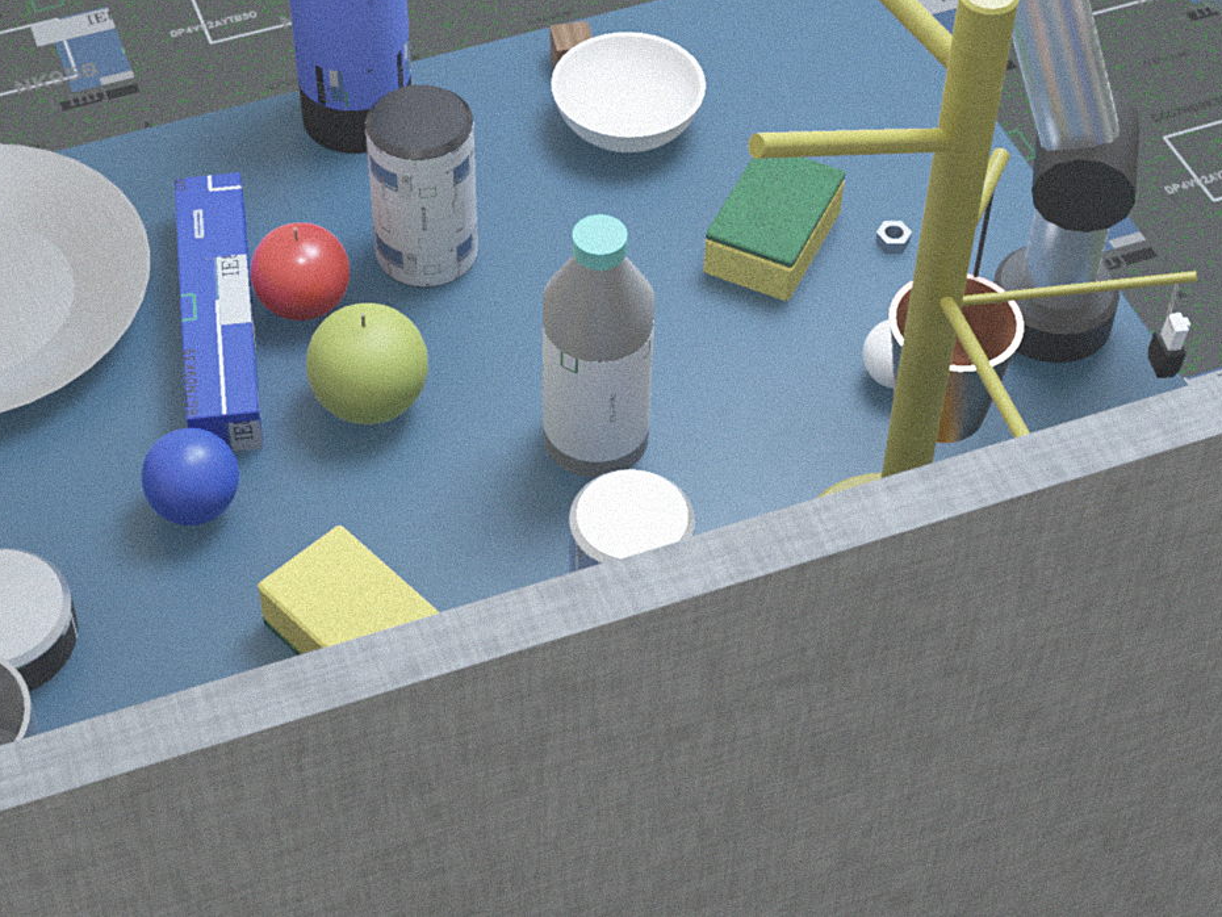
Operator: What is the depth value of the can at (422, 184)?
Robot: 1.47 m
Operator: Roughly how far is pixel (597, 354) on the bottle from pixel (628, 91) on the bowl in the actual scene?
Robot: 0.35 m
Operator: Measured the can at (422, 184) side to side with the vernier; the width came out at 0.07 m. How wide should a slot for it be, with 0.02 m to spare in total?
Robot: 0.09 m
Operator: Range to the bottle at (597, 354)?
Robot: 1.47 m
